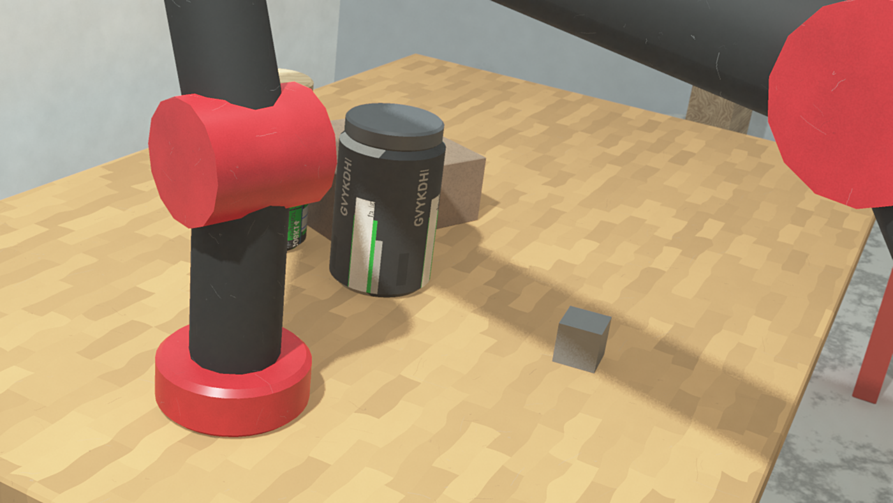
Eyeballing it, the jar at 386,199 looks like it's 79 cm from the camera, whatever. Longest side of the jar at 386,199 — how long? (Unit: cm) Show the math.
Distance: about 86.2 cm
Endpoints: (374, 296), (397, 104)
Size in pixels = sqrt((397 - 374)^2 + (296 - 104)^2) = 193 px
Focal length: about 1080 px
Real size = distance * size in pixels / focal length = 86.2 * 193 / 1080 = 15.4 cm
